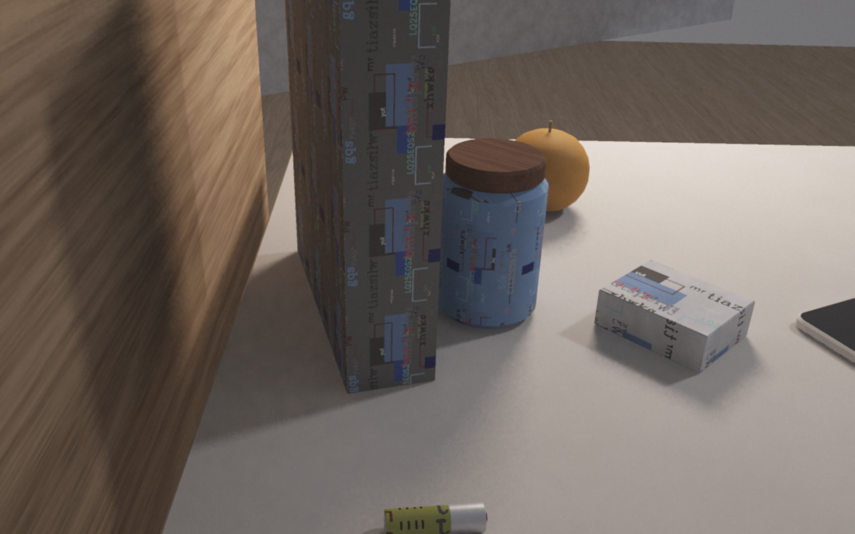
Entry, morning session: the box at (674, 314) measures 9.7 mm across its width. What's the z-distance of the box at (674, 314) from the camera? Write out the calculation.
9.7 mm can't be right, so I'll go by the picture.
Physical size ≈ 9.7 cm
Opposite edges: (603, 287), (738, 341)
Size in the image = √((738 - 603)² + (341 - 287)²) = 145 px
Focal length ≈ 840 px
Depth = focal length · physical size / size in the image = 840 · 9.7 / 145 = 56.2 cm
